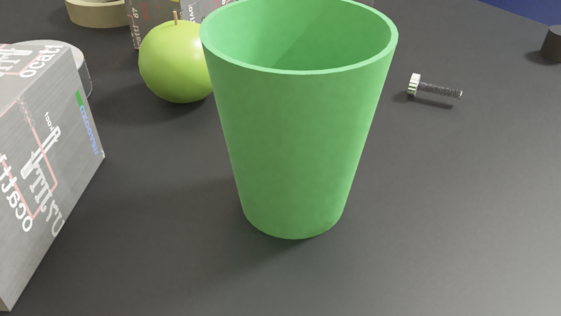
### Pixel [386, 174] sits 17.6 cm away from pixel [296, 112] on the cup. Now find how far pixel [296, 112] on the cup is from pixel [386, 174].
17.6 cm

